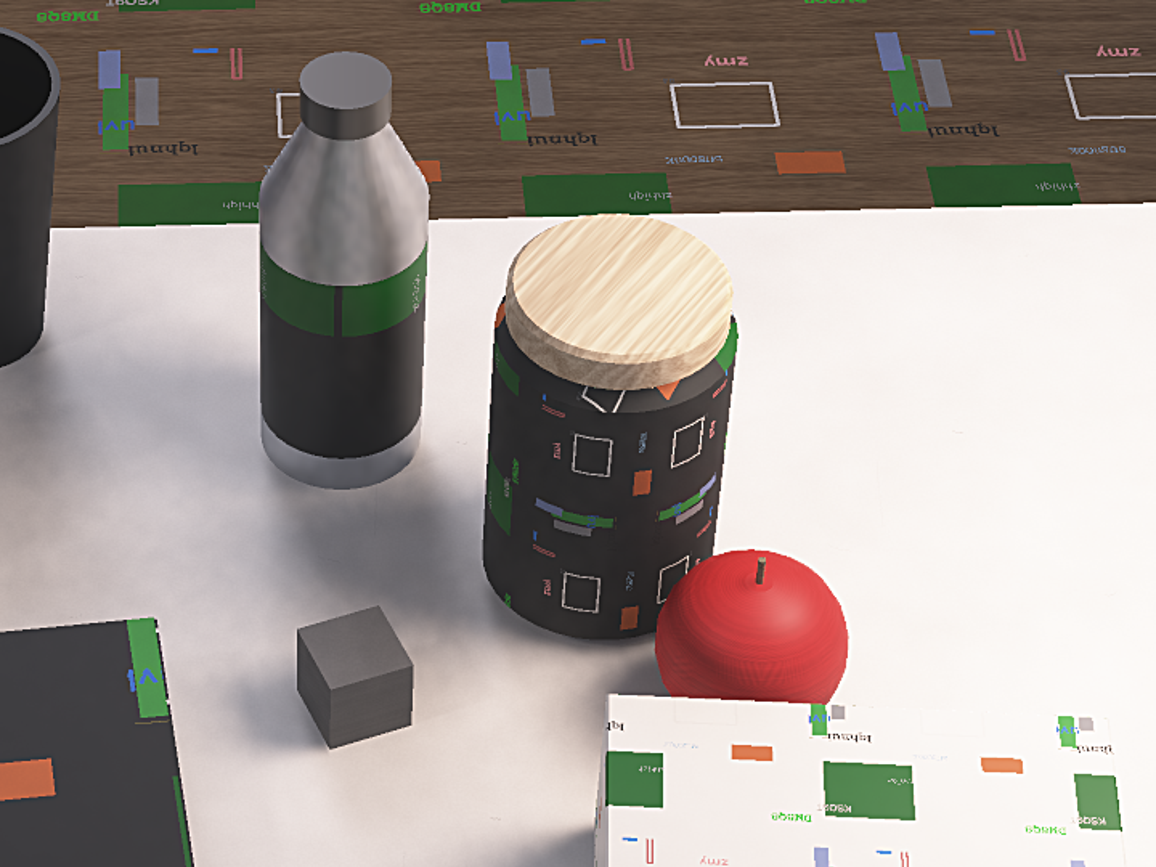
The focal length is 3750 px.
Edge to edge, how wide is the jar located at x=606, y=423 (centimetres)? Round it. roughly 8 cm
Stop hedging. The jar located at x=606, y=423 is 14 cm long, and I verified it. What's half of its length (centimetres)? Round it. 7 cm
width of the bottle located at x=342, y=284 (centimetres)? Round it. roughly 5 cm
